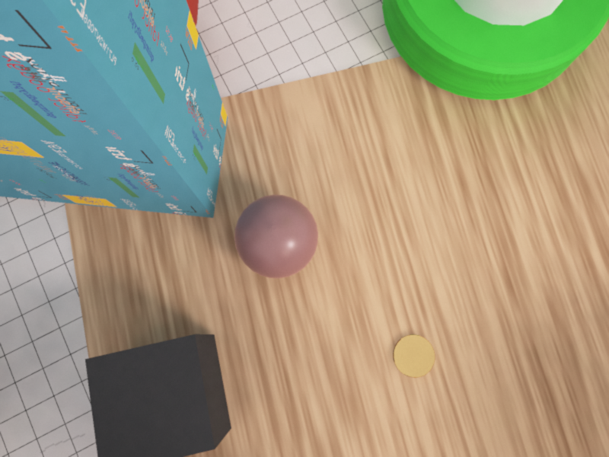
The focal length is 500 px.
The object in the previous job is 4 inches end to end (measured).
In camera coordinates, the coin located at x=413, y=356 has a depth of 10 inches.
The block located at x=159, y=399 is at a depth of 8 inches.
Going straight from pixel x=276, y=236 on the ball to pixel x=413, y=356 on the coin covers 4 inches.
